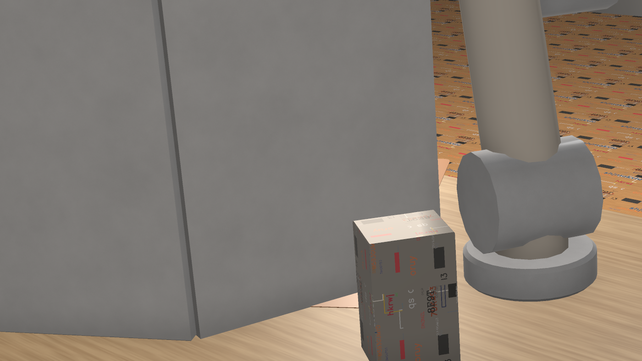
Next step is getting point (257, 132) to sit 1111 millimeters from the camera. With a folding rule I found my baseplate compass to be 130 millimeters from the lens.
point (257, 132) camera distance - 1167 millimeters.
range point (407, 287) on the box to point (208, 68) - 271 millimeters.
